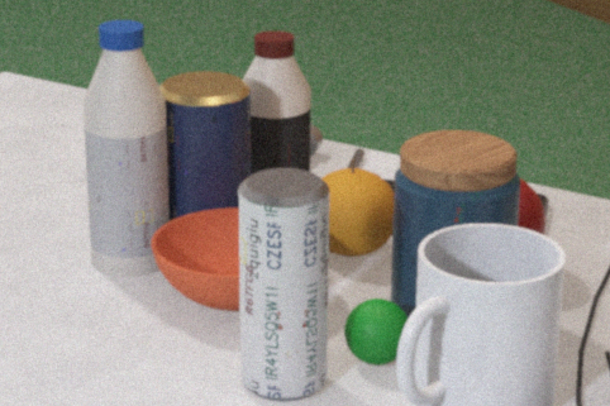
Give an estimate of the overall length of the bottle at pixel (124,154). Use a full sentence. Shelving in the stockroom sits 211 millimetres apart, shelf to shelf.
The span of the bottle at pixel (124,154) along its longest direction is 179 millimetres.
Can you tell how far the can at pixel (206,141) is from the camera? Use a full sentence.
The range from the camera to the can at pixel (206,141) is 1107 millimetres.
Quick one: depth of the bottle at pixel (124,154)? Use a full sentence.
The depth of the bottle at pixel (124,154) is 1079 millimetres.
